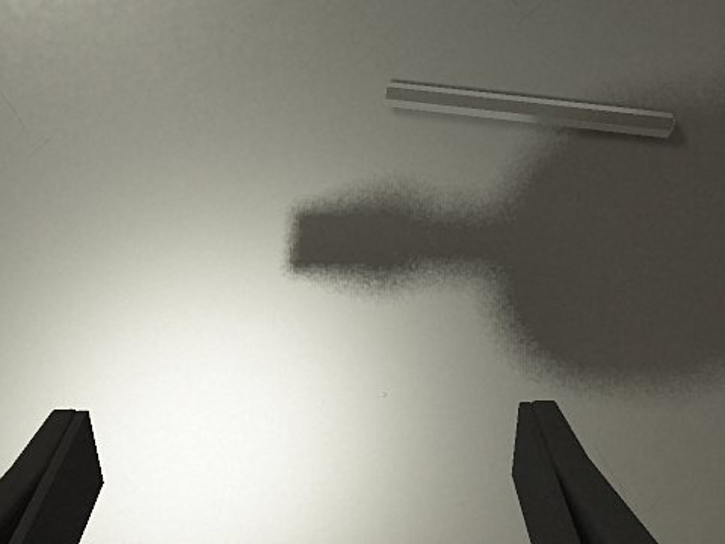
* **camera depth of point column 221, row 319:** 0.243 metres
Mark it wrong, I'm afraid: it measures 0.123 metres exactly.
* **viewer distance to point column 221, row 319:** 0.123 metres
